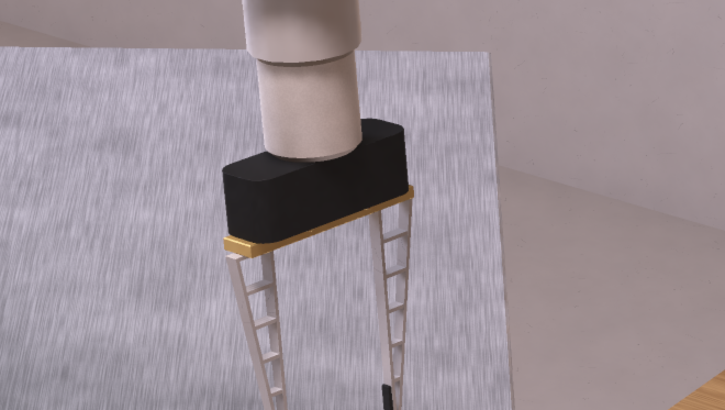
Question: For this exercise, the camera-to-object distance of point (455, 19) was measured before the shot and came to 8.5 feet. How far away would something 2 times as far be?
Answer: 17 feet

